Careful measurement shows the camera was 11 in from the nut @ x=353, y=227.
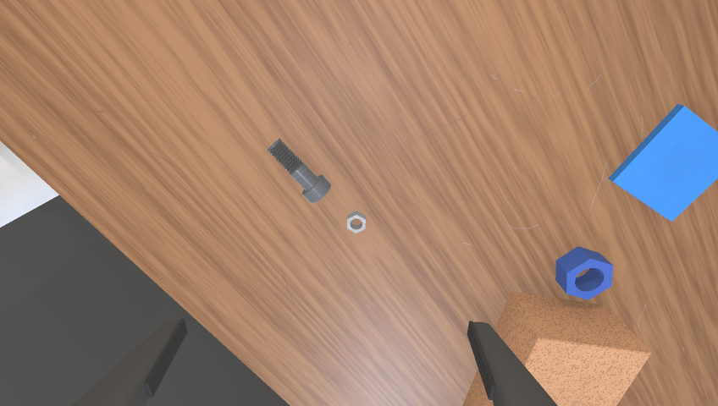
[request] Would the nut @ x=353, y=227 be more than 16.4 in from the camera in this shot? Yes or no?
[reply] no
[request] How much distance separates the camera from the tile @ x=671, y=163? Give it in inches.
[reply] 10.2 in
